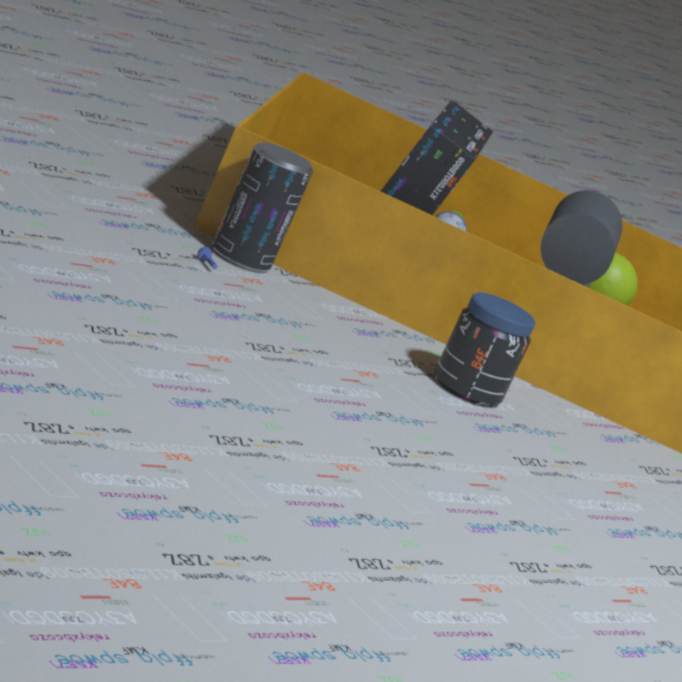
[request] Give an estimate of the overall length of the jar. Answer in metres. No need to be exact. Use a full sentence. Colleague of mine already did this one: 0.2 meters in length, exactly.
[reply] Along its longest axis, the jar measures 0.2 meters.
